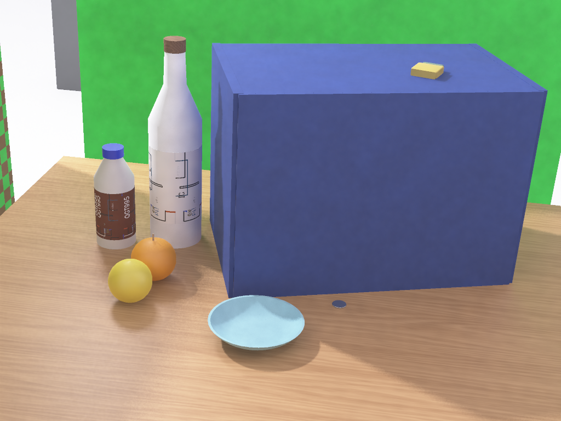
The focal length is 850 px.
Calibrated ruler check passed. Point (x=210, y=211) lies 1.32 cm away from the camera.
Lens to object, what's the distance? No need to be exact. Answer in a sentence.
Roughly 1.32 m. The 1.32 cm figure must have the wrong number or unit.

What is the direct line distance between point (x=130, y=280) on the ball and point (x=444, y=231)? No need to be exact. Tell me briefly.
It's about 0.42 m.

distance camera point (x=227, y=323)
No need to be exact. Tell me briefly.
About 1.07 m from the camera.

